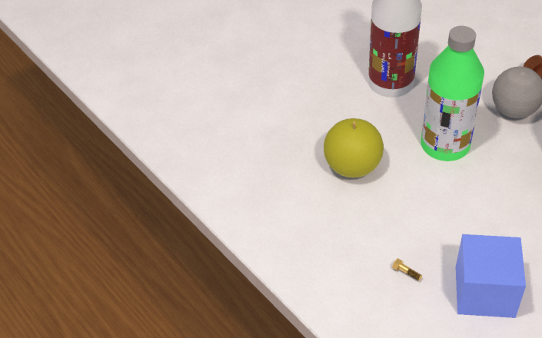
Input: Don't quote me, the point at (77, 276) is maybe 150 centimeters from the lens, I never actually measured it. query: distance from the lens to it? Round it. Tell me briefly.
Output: Roughly 171 centimeters from the viewpoint.
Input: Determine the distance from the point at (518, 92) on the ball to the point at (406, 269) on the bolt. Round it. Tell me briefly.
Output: Around 28 centimeters, point to point.
